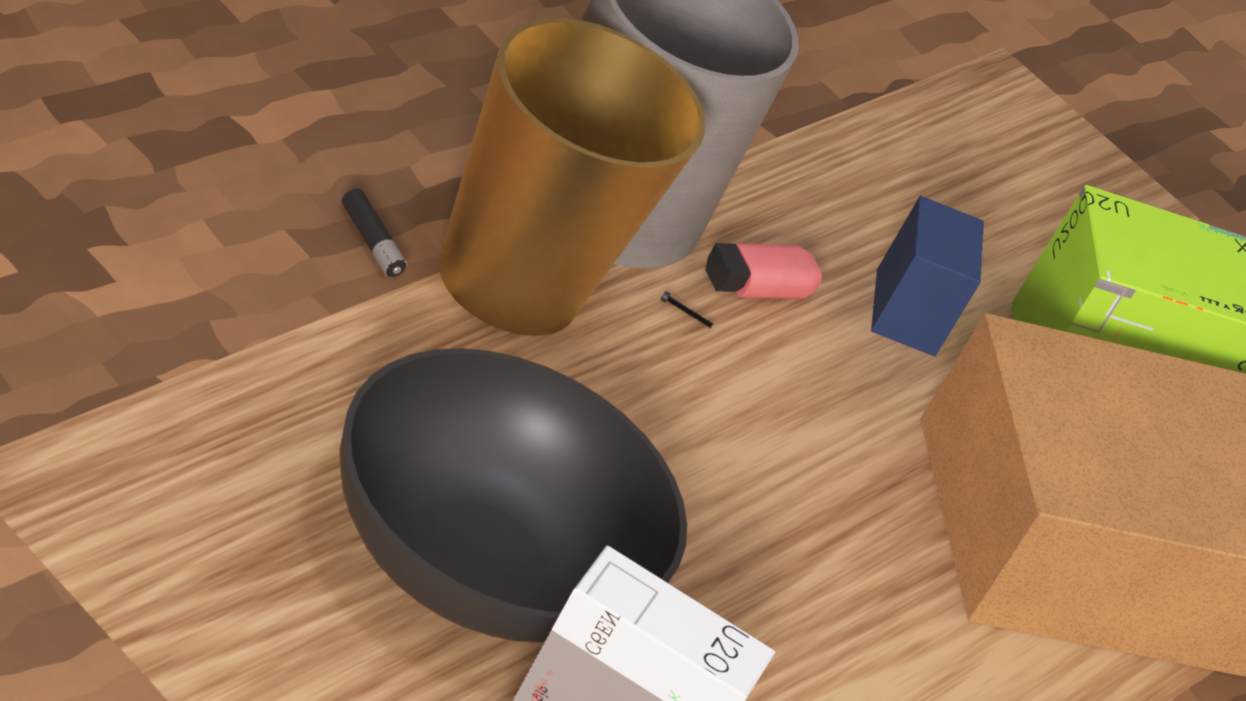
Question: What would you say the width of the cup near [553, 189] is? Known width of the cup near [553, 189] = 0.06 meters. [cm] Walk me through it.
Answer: Actual span = 6.0 cm (given)
Answer: 6.0 cm
